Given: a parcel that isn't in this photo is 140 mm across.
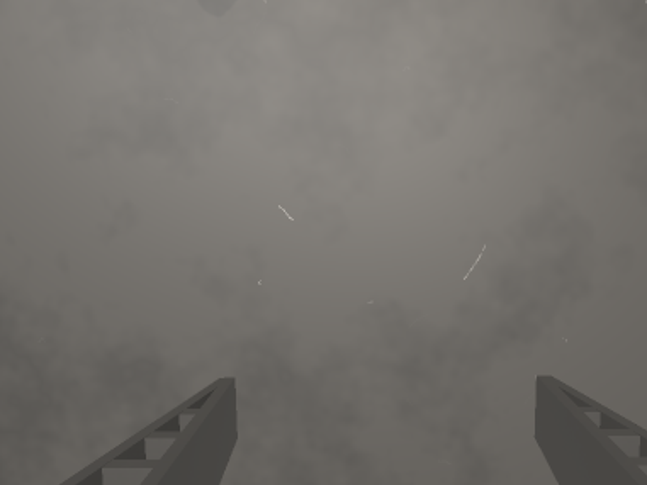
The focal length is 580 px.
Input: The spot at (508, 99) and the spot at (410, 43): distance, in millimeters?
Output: Taking depth into account, the spot at (508, 99) and the spot at (410, 43) are 51 mm apart.
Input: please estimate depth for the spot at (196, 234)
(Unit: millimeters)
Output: The spot at (196, 234) is at a depth of 273 mm.
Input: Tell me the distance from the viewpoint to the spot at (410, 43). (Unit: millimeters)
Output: The distance between the lens and the spot at (410, 43) is 252 mm.
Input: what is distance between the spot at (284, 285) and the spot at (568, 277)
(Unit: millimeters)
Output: Between the spot at (284, 285) and the spot at (568, 277), the distance is 133 mm.
